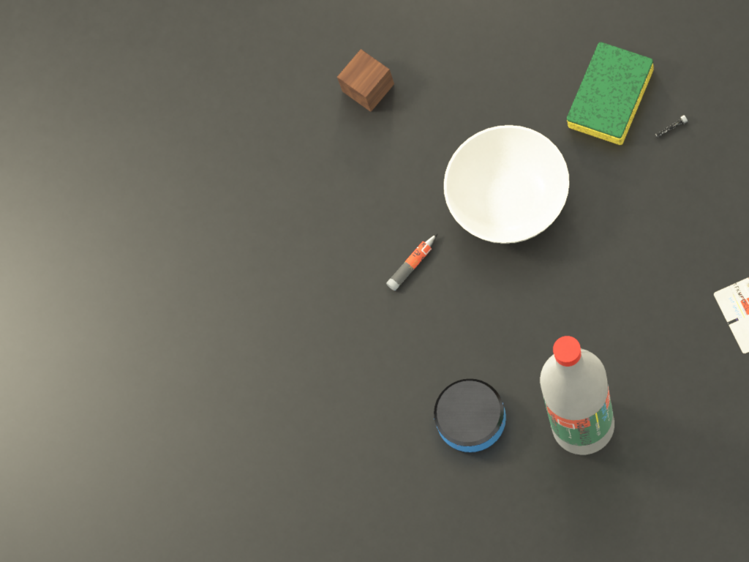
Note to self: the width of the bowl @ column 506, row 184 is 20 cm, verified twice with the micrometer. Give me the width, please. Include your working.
True size = 20.0 cm (given)
No estimate is needed, so the answer is 20.0 cm.
